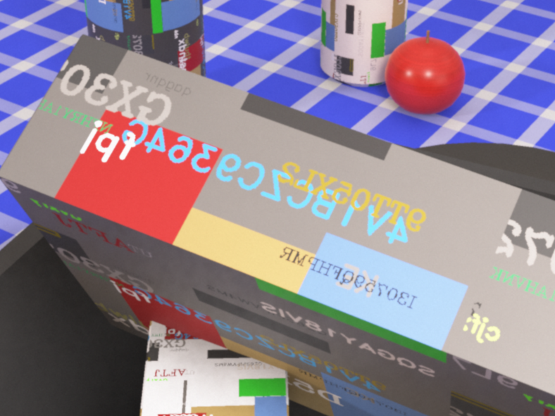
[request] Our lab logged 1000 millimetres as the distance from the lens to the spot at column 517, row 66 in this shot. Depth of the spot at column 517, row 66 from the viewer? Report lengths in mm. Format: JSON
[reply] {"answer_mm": 1000}
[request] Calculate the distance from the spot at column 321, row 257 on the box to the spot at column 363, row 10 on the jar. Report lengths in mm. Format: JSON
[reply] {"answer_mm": 587}
